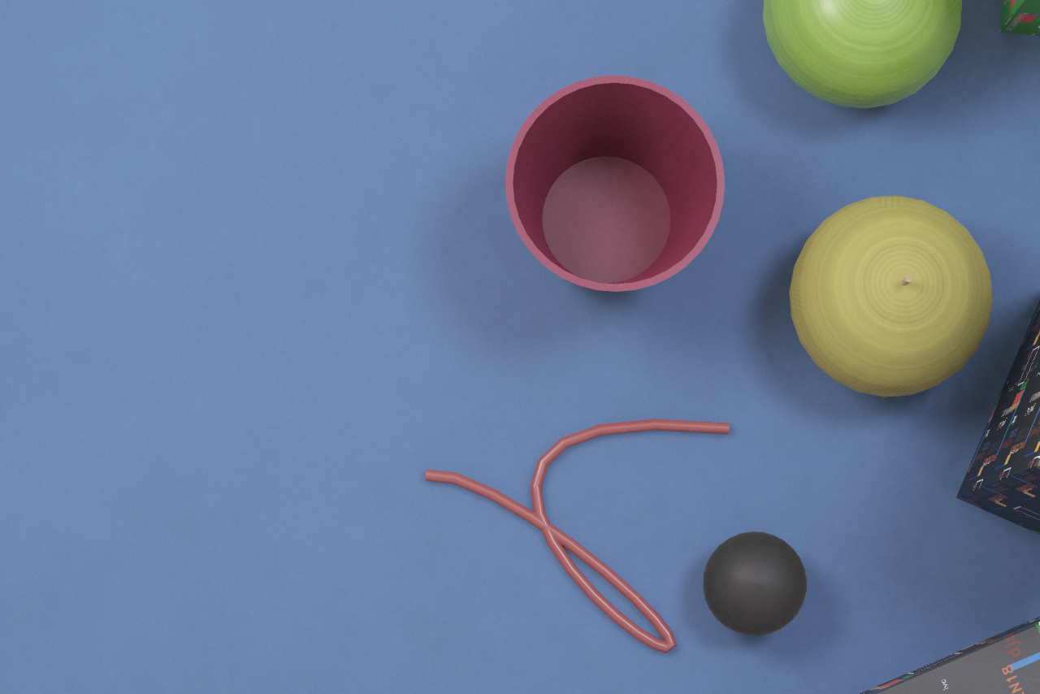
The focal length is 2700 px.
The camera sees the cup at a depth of 115 cm.
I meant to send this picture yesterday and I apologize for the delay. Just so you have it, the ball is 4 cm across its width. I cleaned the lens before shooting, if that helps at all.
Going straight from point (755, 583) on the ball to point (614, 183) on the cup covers 18 cm.
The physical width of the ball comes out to 4 cm.
